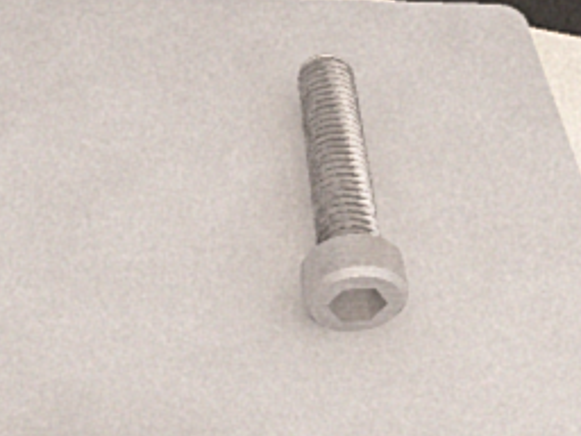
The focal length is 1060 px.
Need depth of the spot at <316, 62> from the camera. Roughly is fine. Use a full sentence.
The distance from the camera to the spot at <316, 62> is 15 in.
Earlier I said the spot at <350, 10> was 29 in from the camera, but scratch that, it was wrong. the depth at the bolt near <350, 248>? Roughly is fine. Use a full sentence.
In camera coordinates, the bolt near <350, 248> has a depth of 12 in.
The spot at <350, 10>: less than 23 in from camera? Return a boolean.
True
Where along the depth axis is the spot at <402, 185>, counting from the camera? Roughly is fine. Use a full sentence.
The depth of the spot at <402, 185> is 15 in.
